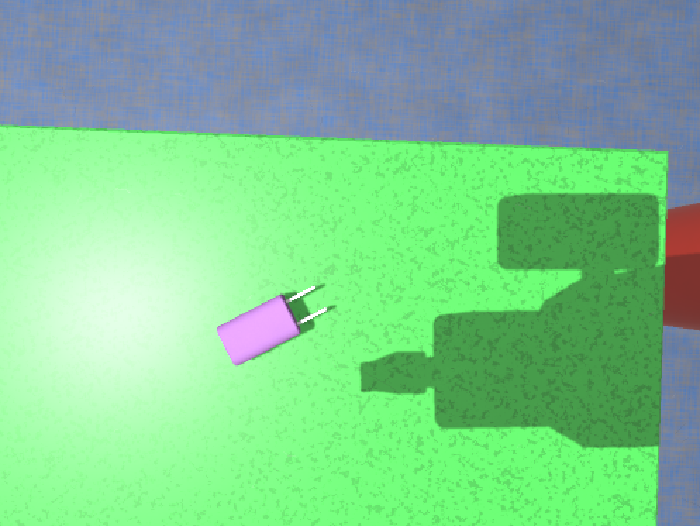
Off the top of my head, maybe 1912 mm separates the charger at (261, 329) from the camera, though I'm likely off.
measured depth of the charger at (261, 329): 294 mm
